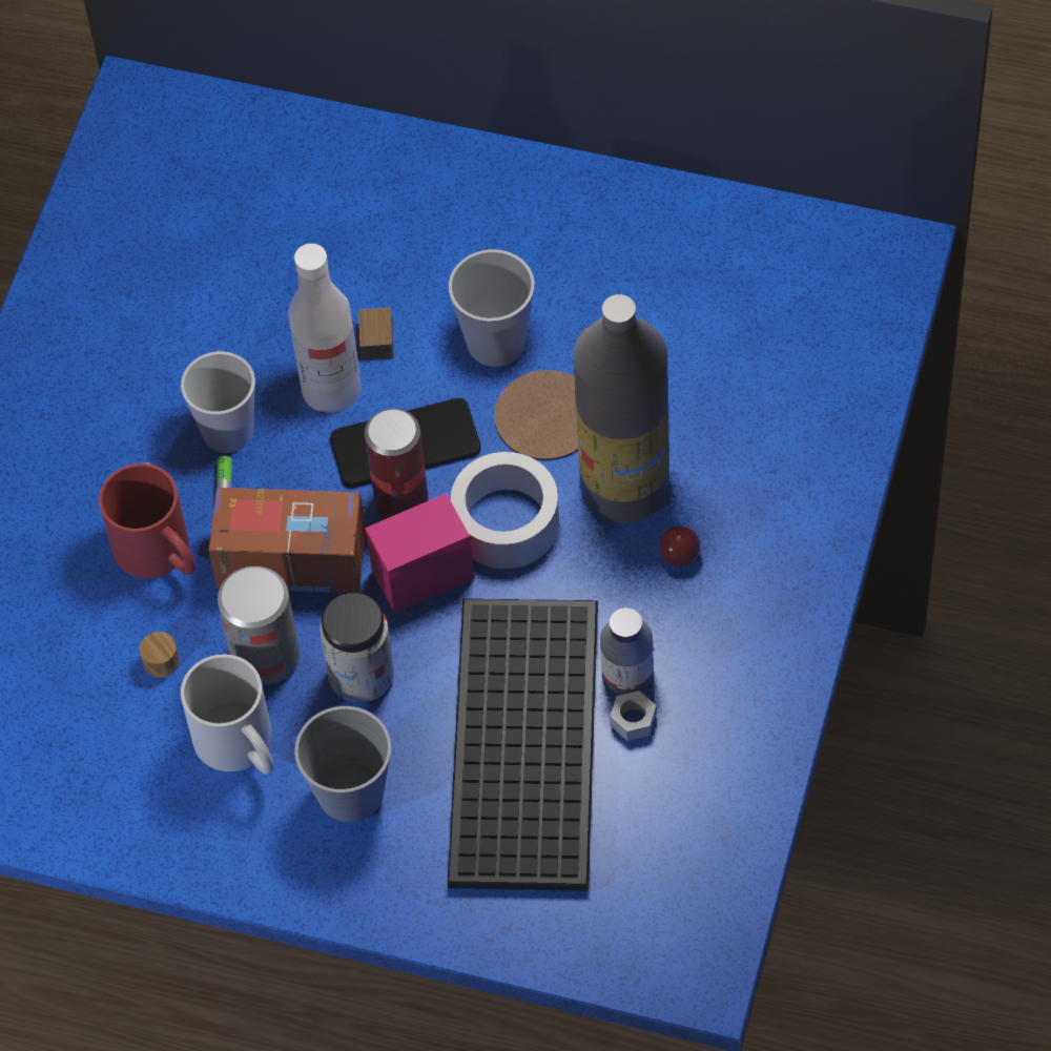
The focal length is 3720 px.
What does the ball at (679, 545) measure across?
4 cm, roughly.

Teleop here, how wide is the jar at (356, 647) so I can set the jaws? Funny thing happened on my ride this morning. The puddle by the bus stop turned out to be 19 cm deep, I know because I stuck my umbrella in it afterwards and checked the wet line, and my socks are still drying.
The jar at (356, 647): about 6 cm.

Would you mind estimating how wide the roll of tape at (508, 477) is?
Probably around 10 cm.

